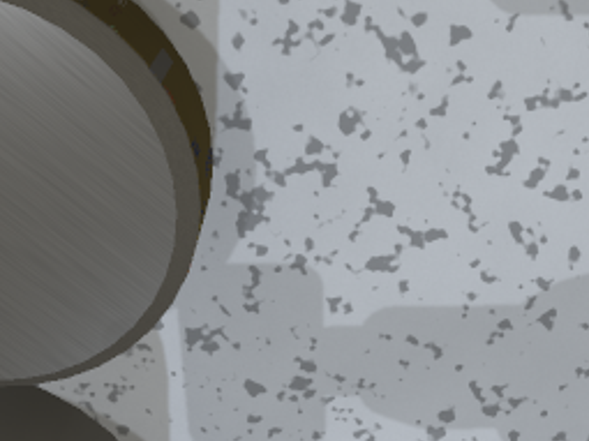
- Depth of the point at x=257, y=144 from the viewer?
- ~0.212 meters
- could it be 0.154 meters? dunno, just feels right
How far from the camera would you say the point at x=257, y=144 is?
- ~0.212 meters
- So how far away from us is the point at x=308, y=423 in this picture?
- ~0.24 meters
